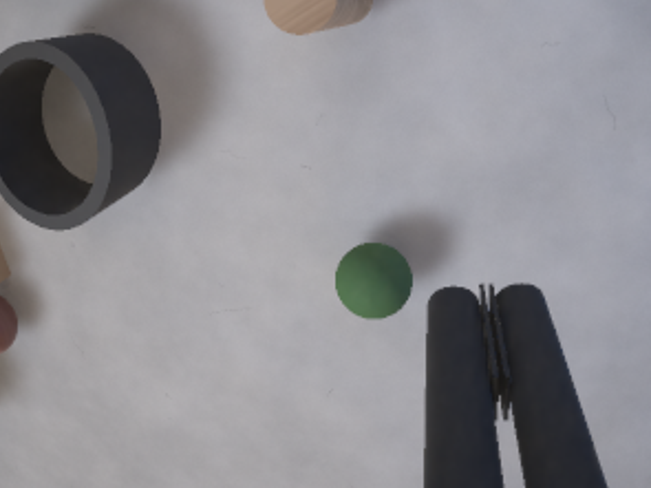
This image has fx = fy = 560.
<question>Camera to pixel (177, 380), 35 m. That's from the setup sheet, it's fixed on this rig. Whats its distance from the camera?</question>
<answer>Roughly 35 cm. The 35 m figure must have the wrong number or unit.</answer>
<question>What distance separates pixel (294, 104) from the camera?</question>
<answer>25.9 cm</answer>
